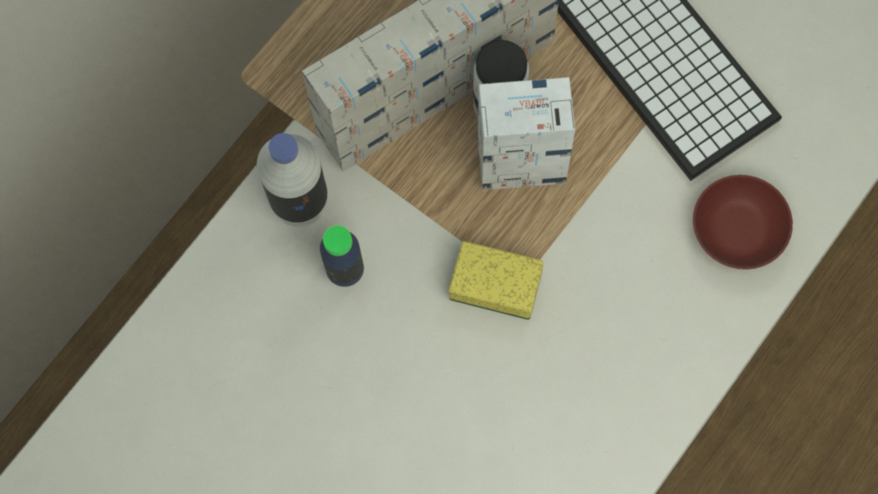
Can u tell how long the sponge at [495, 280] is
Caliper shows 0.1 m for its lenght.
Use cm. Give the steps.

True span = 10.0 cm (as stated)
No estimate is needed, so the answer is 10.0 cm.
